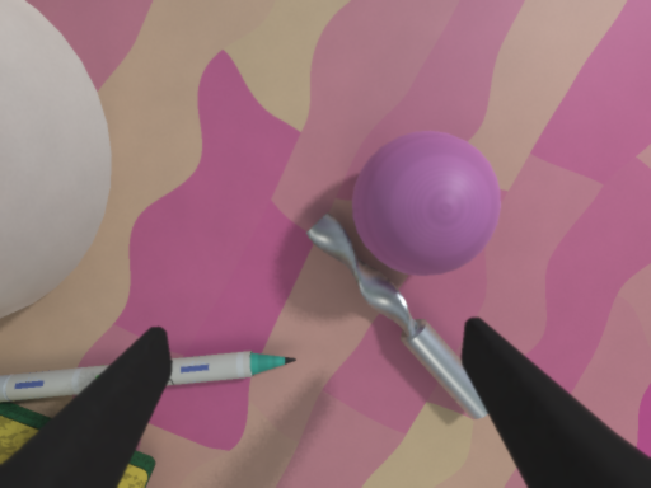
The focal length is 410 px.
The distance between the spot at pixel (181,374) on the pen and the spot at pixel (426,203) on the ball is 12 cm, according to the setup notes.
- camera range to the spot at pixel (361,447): 18.8 cm.
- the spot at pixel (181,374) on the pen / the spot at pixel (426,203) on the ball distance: 12 cm.
